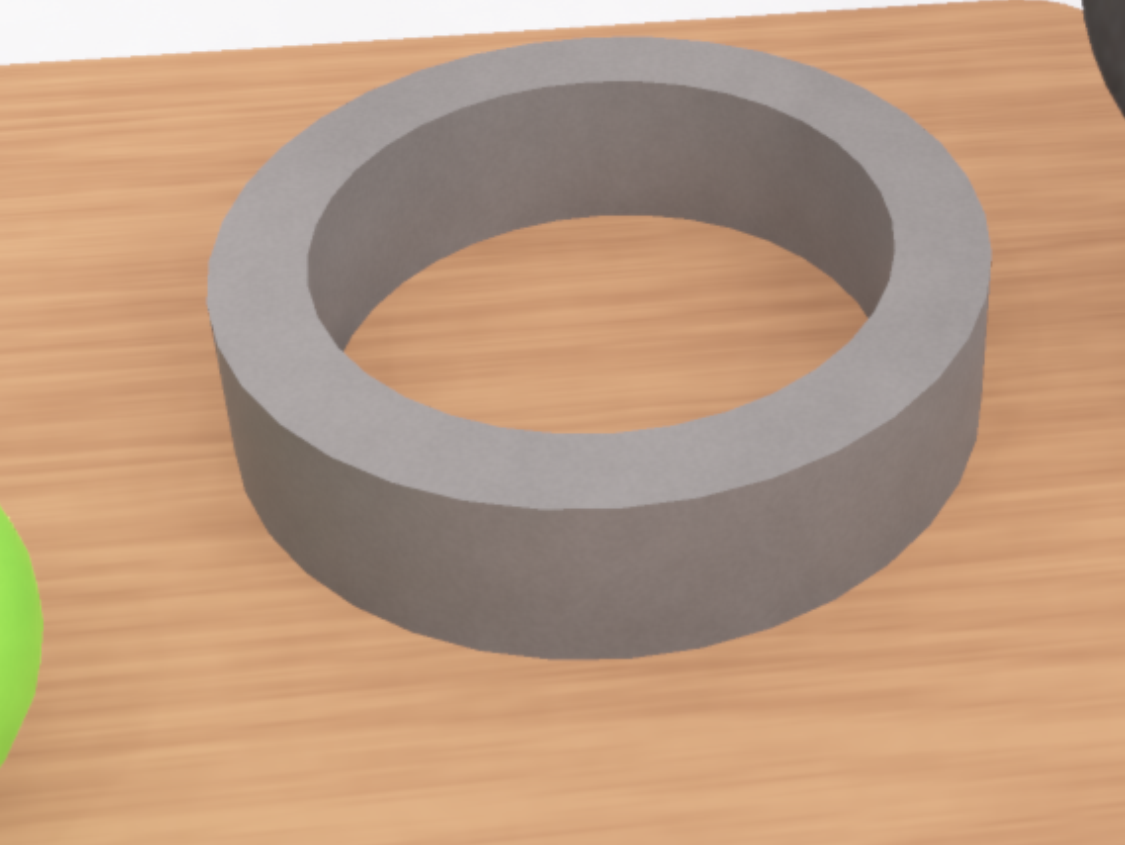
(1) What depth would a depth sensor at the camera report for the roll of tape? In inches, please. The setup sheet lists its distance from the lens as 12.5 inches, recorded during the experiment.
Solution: That's given as 12.5 inches.
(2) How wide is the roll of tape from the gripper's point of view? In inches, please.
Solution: 4.9 inches wide.
